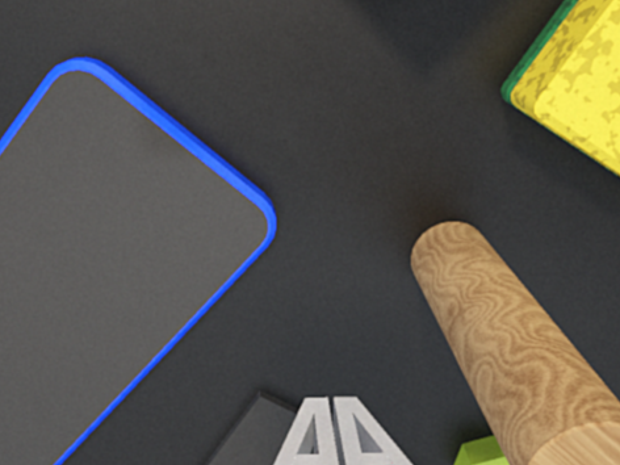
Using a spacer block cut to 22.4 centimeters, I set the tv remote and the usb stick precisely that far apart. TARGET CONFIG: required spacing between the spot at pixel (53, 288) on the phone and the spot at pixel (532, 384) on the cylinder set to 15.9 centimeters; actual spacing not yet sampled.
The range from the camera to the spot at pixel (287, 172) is 16.8 centimeters.
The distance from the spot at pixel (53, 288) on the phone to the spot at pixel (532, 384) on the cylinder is 12.6 centimeters.
